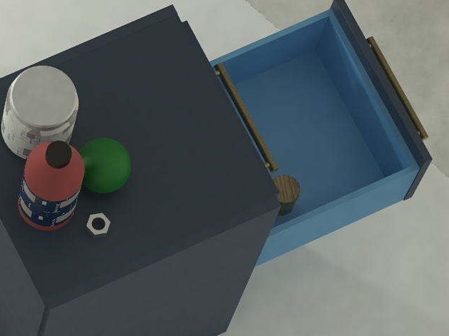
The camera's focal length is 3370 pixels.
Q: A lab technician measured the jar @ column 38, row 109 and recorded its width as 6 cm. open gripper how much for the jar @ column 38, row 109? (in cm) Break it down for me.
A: Actual size ~ 6.0 cm (as stated)
There's nothing to calculate: the width is 6.0 cm.
